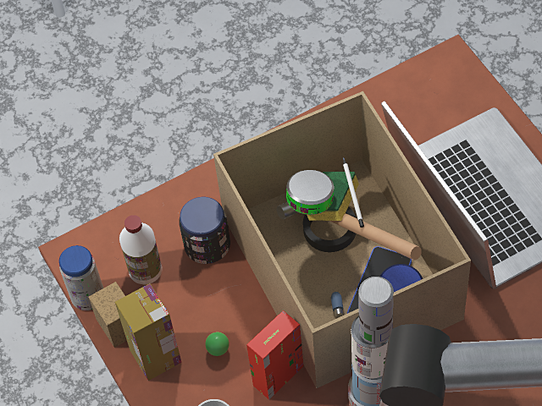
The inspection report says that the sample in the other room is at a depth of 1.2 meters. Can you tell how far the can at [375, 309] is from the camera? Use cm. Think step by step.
Actual size: about 5.0 cm
Endpoints: (359, 310), (392, 310)
Apparent size = 392 - 359 = 33 px
Focal length: about 1470 px
Distance = focal length * actual size / apparent size = 1470 * 5.0 / 33 = 222.7 cm
